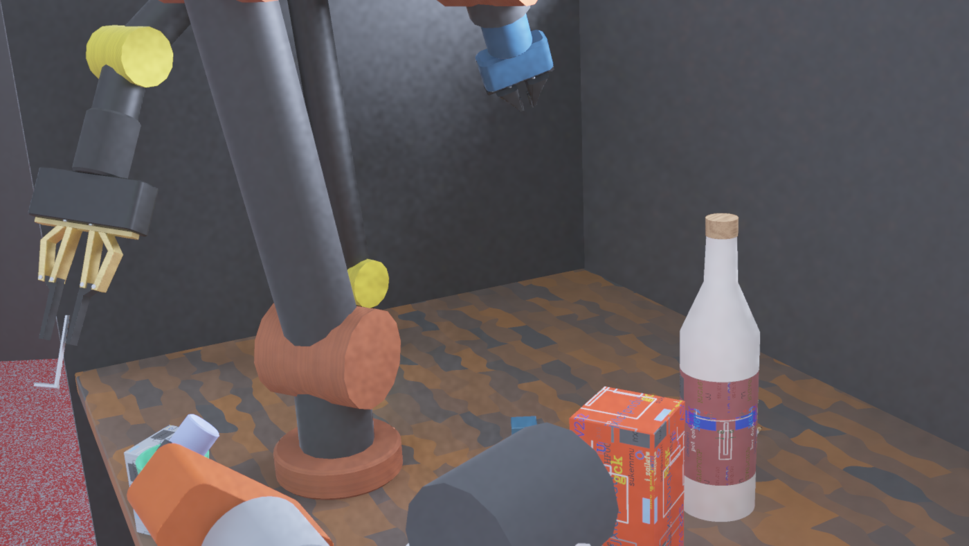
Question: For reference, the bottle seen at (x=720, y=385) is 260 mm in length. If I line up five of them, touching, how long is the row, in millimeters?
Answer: That would be 1300 mm.

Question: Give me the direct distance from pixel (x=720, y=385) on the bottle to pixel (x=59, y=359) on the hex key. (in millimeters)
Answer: I get 582 mm.

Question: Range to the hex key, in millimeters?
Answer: It's 993 mm away.

